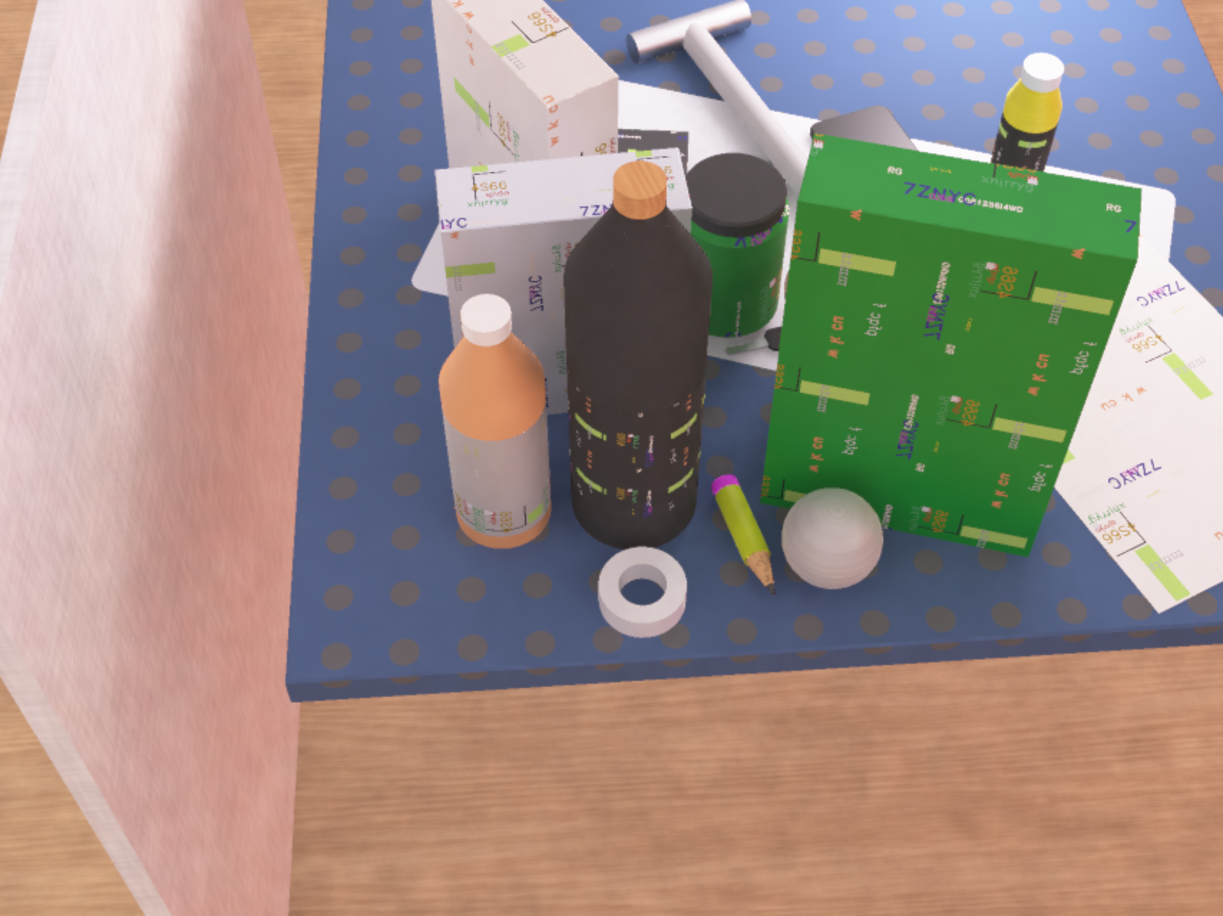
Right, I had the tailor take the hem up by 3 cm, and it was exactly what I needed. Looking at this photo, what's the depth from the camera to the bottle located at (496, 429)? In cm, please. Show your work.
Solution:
Physical span ≈ 6.4 cm
Edges: (444, 424), (546, 418)
Apparent span = √((546 - 444)² + (424 - 418)²) = 102 px
Focal length ≈ 1640 px
Depth = focal length × physical span / apparent span = 1640 × 6.4 / 102 = 102.9 cm
